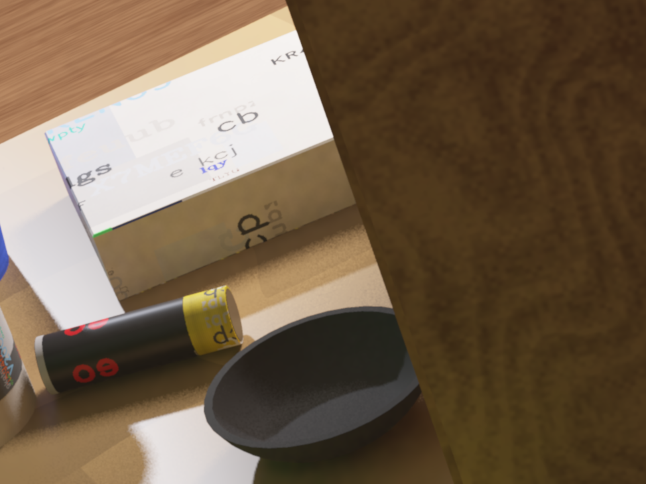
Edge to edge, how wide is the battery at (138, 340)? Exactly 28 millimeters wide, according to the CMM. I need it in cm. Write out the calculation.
Actual size ≈ 2.8 cm (your figure)
No estimate is needed, so the answer is 2.8 cm.
